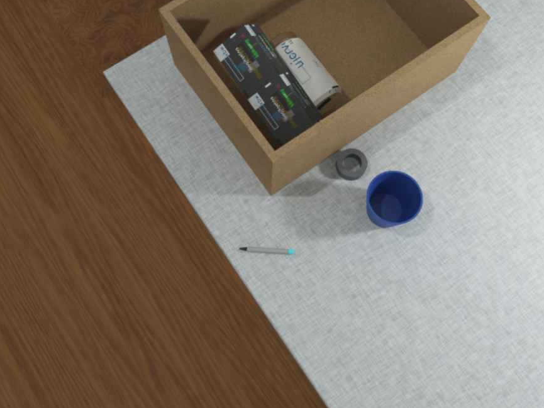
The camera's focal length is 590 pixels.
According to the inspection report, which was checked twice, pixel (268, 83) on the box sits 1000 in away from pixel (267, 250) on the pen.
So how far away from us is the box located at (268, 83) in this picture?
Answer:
35 in
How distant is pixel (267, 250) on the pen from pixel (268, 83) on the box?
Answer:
1000 in can't be right. It looks like about 10.4 in.
